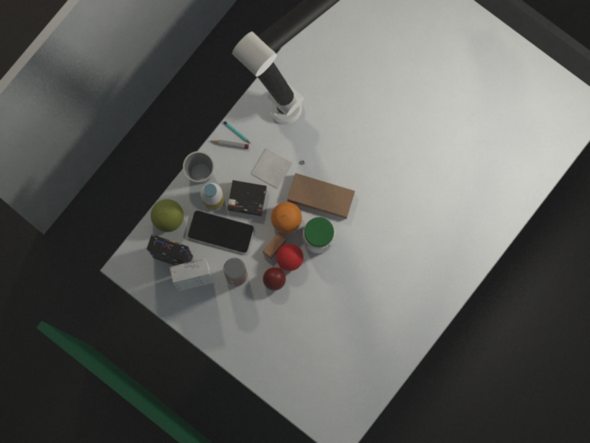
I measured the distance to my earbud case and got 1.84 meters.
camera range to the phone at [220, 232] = 3.39 meters
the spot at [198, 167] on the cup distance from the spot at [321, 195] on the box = 0.31 meters
